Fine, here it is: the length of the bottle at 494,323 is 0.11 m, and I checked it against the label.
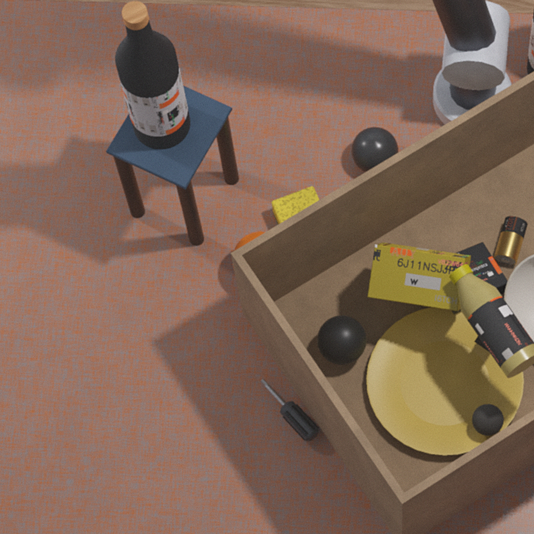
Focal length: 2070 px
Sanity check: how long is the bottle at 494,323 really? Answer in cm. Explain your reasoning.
Physical size = 11.0 cm, as given
Answer: 11.0 cm
